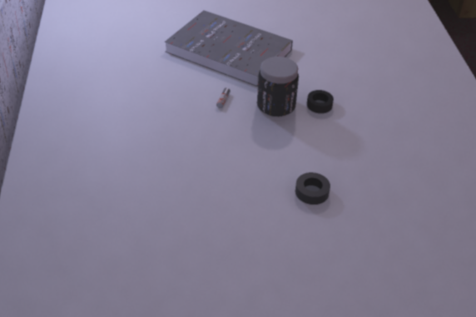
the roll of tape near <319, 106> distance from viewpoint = 1.32 meters
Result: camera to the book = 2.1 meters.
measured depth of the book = 2.1 meters
